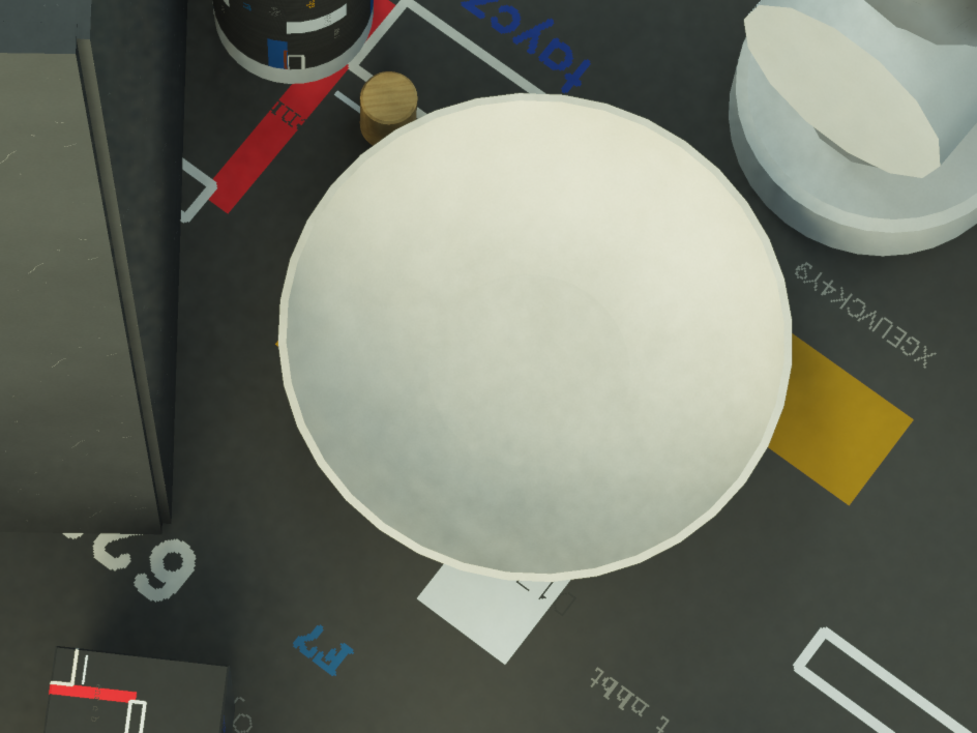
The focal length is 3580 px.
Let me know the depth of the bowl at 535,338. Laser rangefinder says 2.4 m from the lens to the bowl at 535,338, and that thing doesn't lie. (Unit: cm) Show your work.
Distance from the camera ≈ 240.0 cm (given)
No estimate is needed, so the answer is 240.0 cm.
